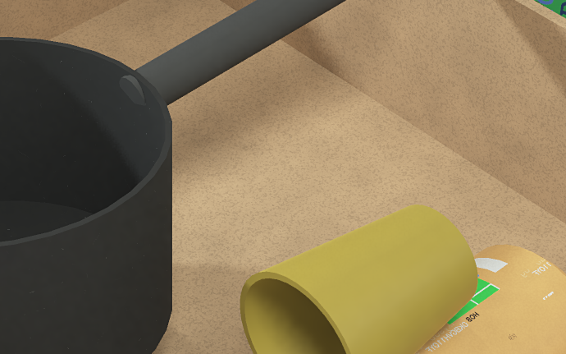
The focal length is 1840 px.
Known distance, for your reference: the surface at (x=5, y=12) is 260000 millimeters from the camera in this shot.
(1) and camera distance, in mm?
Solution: Roughly 1046 millimeters. The 260000 millimeters figure must have the wrong number or unit.
